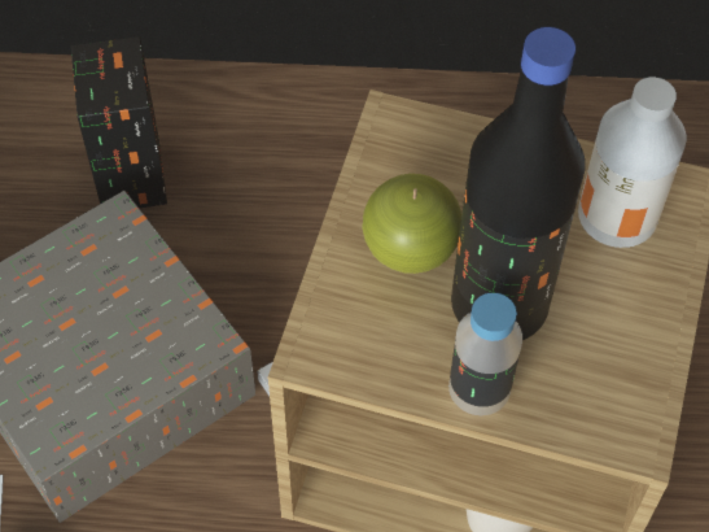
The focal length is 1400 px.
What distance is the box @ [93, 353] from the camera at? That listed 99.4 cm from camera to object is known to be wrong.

126.7 cm

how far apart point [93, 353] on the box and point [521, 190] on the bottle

52.2 cm

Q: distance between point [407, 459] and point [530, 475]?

10.2 cm

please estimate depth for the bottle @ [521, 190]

89.5 cm

